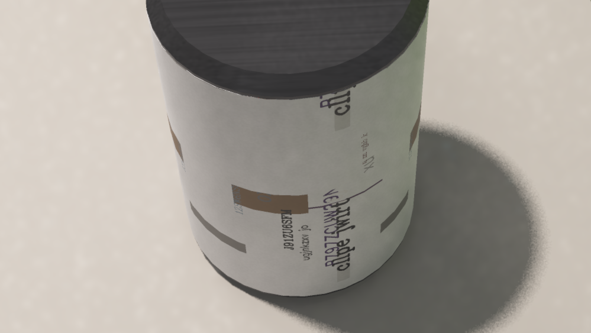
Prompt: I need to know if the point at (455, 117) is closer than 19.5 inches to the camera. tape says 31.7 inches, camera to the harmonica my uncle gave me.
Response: yep

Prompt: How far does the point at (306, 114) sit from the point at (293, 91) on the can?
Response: approx. 0.4 inches

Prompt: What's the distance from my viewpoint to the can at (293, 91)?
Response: approx. 11.8 inches

